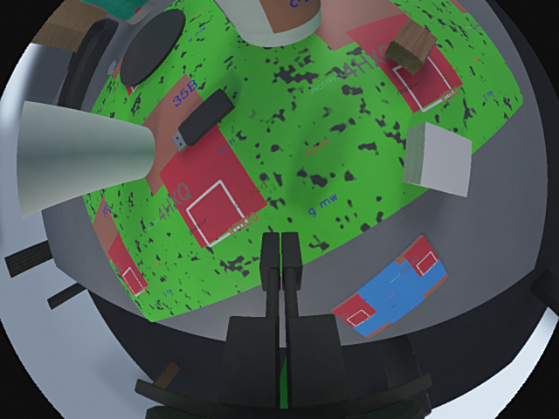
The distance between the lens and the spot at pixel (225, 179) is 118 mm.
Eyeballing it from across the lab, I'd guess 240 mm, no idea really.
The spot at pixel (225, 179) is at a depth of 118 mm.
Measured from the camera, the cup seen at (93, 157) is 69 mm away.
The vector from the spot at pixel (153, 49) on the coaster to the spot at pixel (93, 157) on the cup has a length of 131 mm.
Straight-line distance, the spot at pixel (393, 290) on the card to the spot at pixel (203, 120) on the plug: 176 mm.
